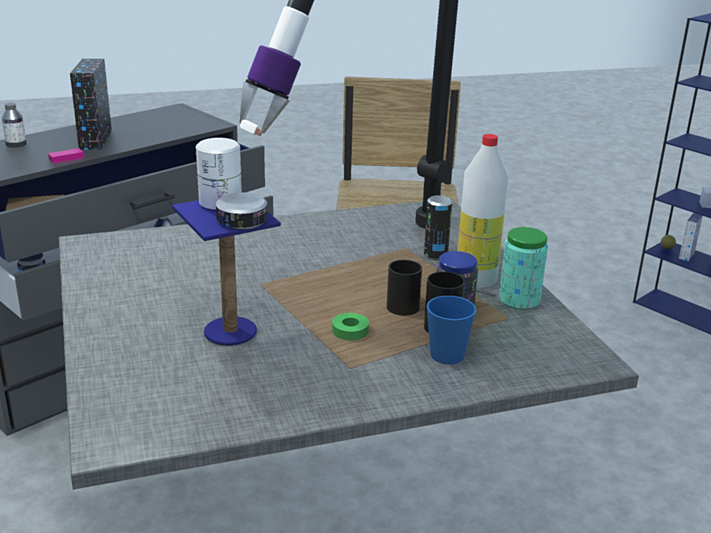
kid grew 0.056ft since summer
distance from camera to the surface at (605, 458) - 9ft
